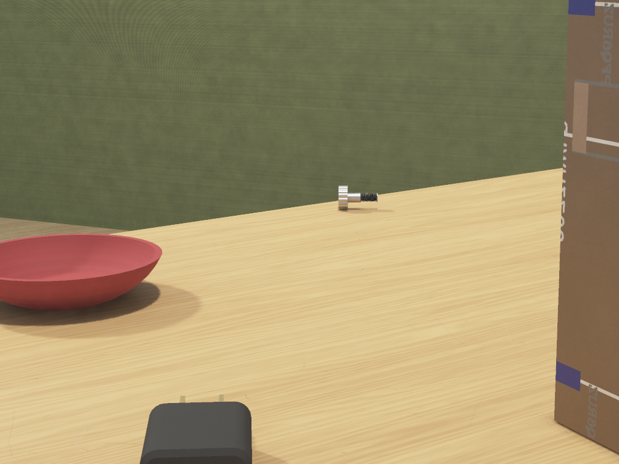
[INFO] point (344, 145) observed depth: 436 centimetres
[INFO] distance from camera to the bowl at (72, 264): 61 centimetres
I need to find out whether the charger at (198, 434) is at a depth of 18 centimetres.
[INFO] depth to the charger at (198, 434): 37 centimetres
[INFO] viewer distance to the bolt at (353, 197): 76 centimetres
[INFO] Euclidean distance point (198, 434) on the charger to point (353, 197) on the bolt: 40 centimetres
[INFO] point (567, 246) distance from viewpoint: 41 centimetres
